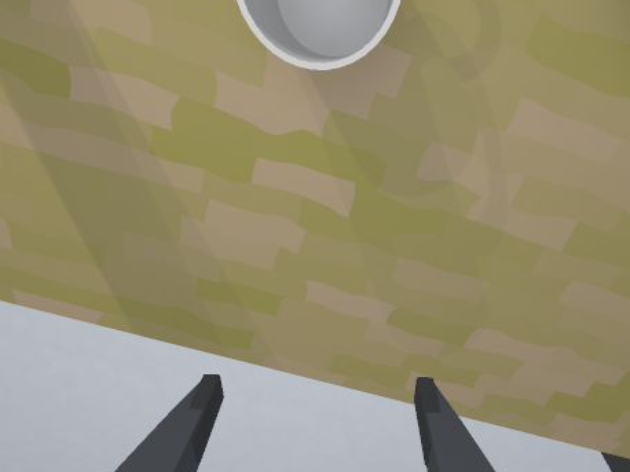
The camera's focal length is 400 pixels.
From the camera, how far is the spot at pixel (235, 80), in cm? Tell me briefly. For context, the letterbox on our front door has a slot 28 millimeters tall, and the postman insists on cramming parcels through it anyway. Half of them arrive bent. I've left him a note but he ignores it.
About 28.8 centimetres.
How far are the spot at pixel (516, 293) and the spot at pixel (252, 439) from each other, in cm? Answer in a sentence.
The distance is about 169.2 centimetres.
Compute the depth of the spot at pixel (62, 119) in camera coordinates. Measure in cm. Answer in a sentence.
Its depth is about 31.6 centimetres.
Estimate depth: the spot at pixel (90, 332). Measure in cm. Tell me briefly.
156 centimetres.
